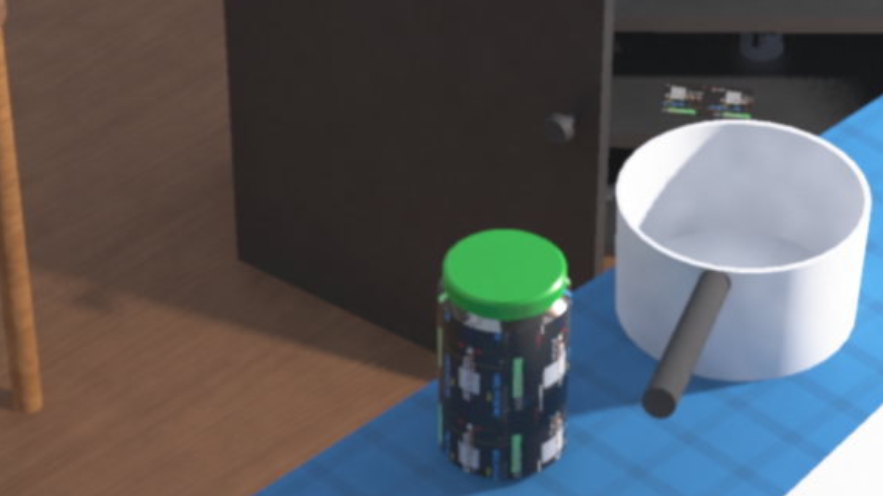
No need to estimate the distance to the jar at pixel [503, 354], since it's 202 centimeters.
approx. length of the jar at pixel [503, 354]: 16 centimeters
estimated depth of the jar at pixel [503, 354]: 202 centimeters
